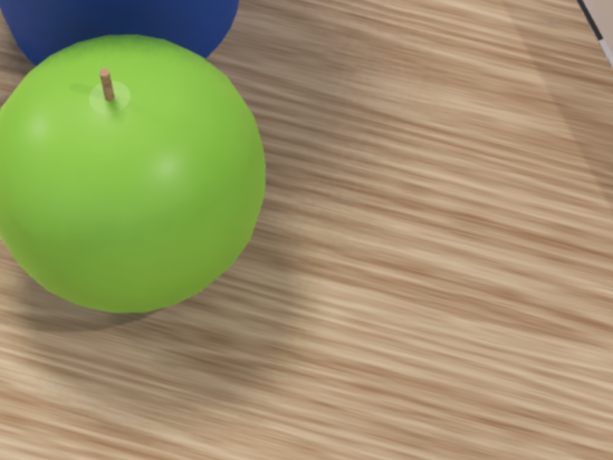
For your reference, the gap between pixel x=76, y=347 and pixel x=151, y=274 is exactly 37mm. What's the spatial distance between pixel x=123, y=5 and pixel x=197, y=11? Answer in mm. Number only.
23
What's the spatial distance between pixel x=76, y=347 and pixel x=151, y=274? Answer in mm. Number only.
37
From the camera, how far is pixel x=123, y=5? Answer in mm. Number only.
800
